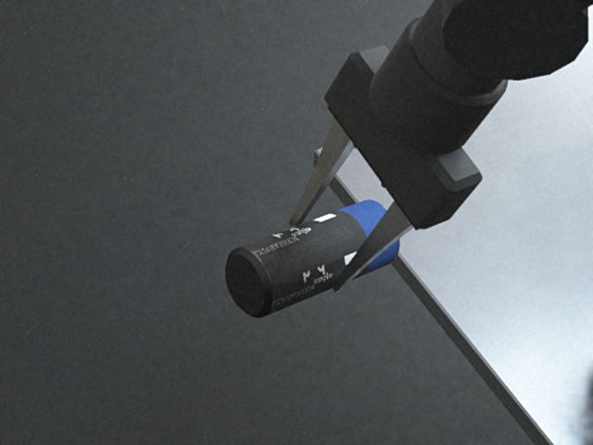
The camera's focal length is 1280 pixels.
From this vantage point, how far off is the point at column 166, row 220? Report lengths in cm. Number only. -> 202
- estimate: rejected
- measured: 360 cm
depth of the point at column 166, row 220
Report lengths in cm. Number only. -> 360
